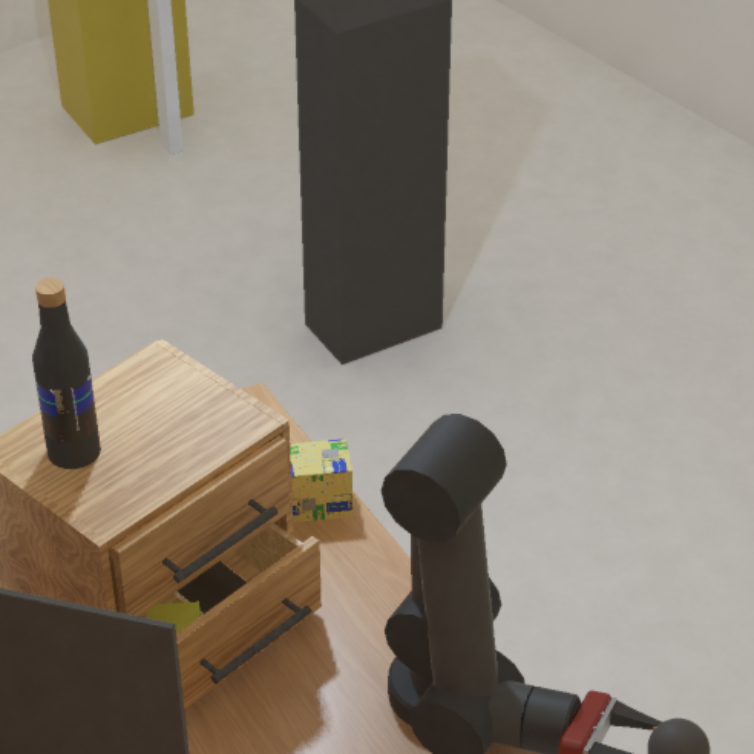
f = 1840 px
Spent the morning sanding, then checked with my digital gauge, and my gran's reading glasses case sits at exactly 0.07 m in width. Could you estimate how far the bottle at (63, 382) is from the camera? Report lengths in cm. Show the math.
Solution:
Real size ≈ 5.7 cm
Endpoints: (36, 377), (89, 369)
Size in pixels = √((89 − 36)² + (377 − 369)²) = 54 px
Distance from the camera = focal length × real size ÷ size in pixels = 1840 × 5.7 ÷ 54 = 194.2 cm
